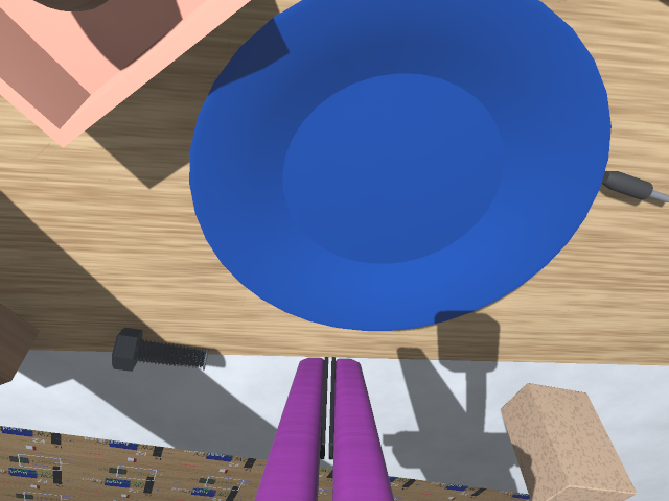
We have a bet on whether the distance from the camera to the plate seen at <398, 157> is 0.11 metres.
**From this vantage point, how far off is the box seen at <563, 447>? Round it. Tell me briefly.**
0.35 metres from the camera.

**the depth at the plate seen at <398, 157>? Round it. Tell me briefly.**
The plate seen at <398, 157> sits about 0.24 metres away.

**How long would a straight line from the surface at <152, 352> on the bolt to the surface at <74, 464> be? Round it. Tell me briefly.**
They're about 2.06 metres apart.

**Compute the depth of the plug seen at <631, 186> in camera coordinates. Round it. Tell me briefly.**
Maybe 0.25 metres.

